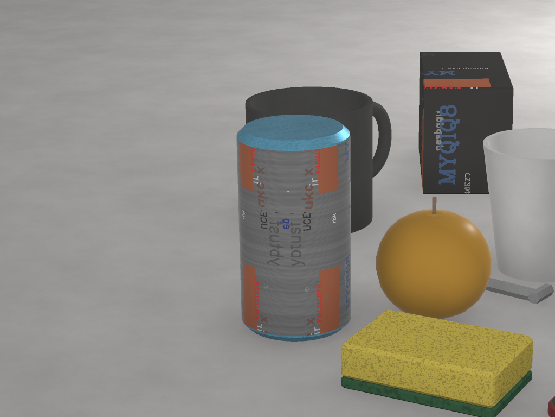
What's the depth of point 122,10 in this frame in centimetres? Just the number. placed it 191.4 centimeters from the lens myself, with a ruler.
191.4

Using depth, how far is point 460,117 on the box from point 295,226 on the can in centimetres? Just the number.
31.1

